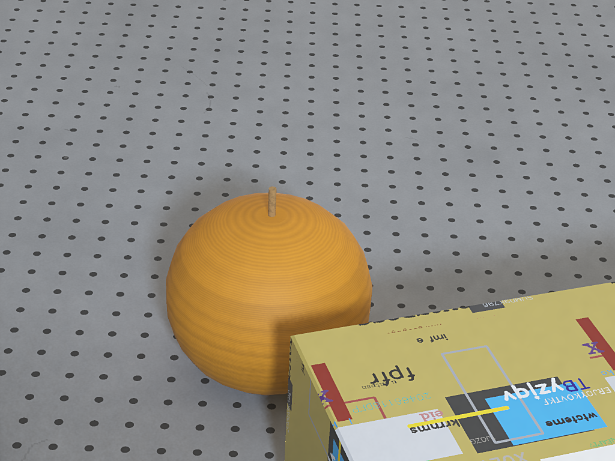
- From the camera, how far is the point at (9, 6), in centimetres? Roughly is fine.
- 70 cm
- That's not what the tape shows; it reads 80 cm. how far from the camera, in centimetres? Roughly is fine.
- 80 cm
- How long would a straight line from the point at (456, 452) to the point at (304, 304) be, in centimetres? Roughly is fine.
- 10 cm
